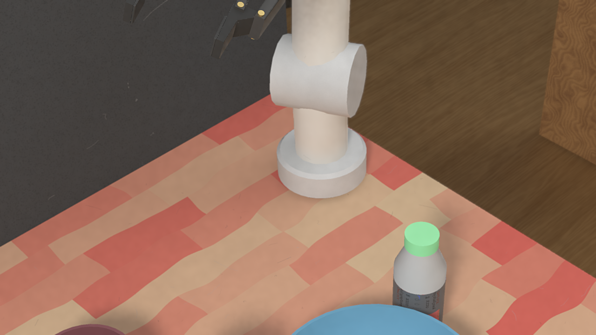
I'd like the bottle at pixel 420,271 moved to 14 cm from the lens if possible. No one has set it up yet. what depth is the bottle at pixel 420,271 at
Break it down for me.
Actual size: about 4.5 cm
Edges: (393, 268), (445, 273)
Size in pixels = sqrt((445 - 393)^2 + (273 - 268)^2) = 52 px
Focal length: about 990 px
Distance = focal length * actual size / size in pixels = 990 * 4.5 / 52 = 85.7 cm
